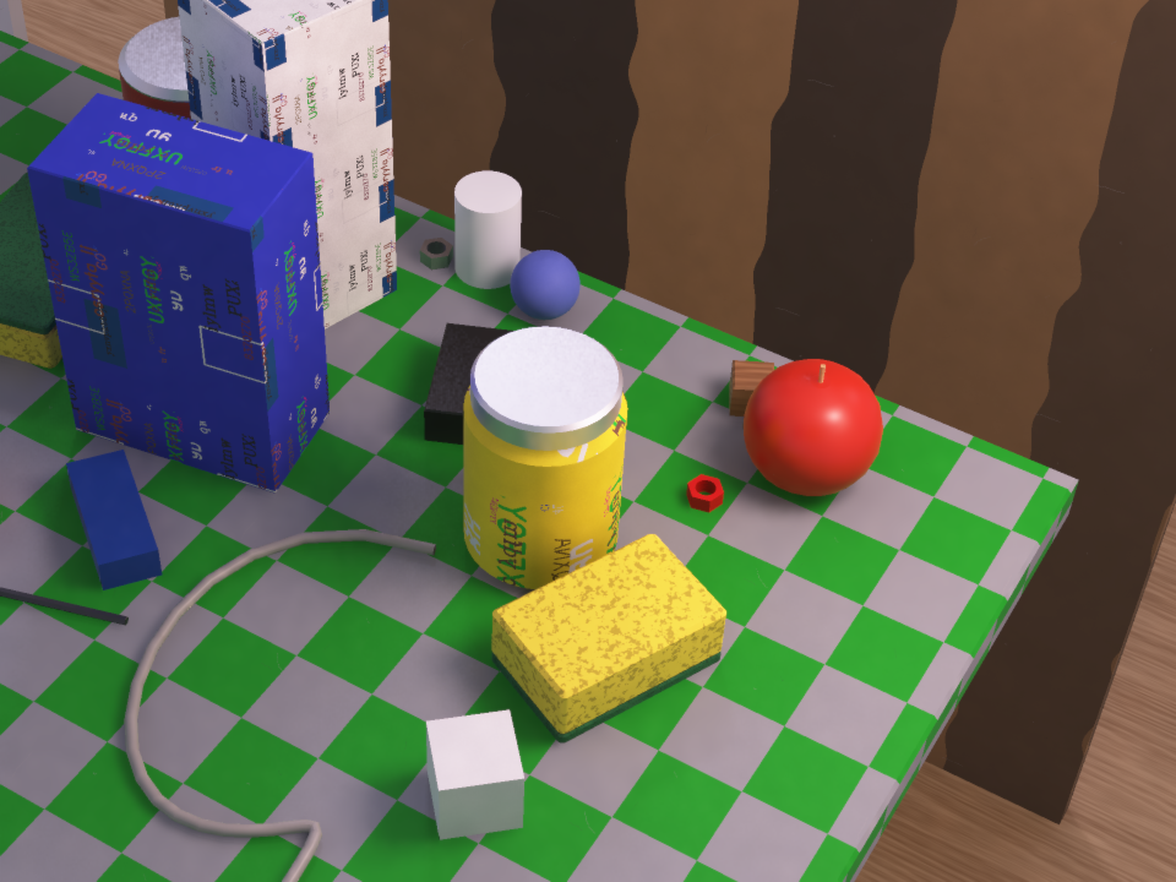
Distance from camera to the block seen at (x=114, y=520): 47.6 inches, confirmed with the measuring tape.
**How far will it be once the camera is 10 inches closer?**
37.6 inches

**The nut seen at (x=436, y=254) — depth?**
55.1 inches

